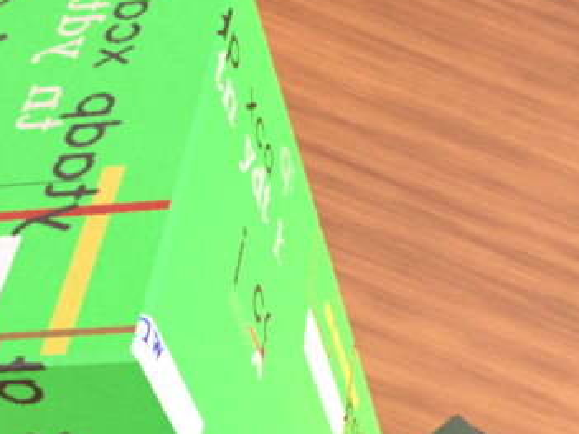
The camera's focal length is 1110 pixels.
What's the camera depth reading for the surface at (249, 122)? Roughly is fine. 16 cm.
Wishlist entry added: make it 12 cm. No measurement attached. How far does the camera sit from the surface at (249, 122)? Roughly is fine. 16 cm.
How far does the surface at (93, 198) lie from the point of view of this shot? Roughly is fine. 13 cm.
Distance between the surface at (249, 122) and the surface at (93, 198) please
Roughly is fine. 3 cm.
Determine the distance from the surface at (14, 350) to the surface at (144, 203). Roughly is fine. 2 cm.
